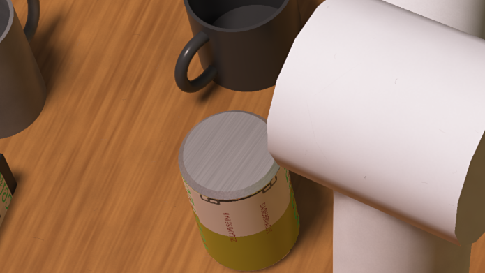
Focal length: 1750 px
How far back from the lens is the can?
119.9 centimetres.
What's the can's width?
7.2 centimetres.
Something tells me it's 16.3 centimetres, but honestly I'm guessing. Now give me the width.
7.2 centimetres.
